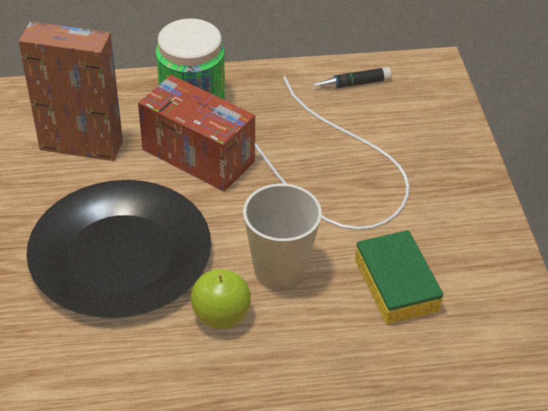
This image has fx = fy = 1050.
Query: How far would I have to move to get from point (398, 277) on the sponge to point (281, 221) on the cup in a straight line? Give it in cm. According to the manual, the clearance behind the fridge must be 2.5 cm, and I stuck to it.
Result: 13.7 cm
